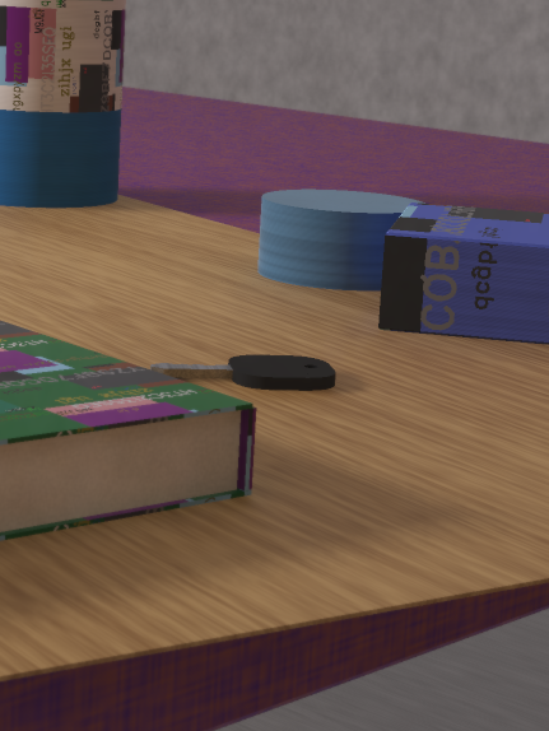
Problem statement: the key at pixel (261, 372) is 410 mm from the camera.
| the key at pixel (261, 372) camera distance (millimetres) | 410 |
